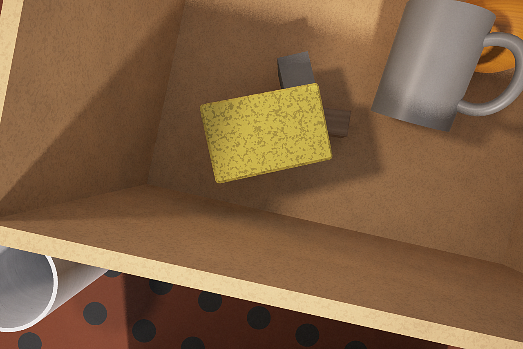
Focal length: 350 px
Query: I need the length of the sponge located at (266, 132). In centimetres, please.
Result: 9.3 cm.
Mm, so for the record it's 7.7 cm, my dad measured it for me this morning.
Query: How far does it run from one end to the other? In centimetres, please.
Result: 7.7 cm.
